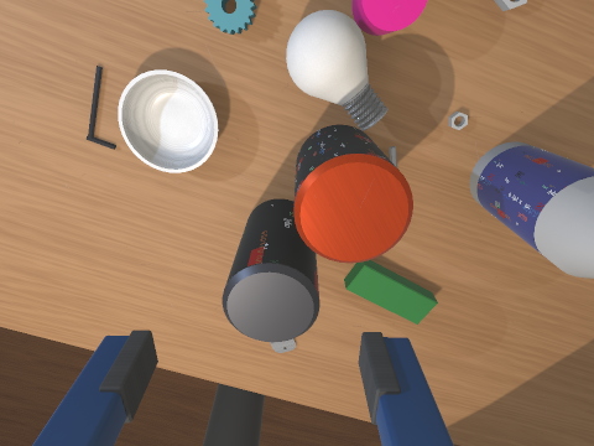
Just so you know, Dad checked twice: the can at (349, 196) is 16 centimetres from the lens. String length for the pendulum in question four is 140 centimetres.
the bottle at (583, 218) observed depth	15.5 centimetres
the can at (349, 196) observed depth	16 centimetres
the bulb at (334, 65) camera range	17.4 centimetres
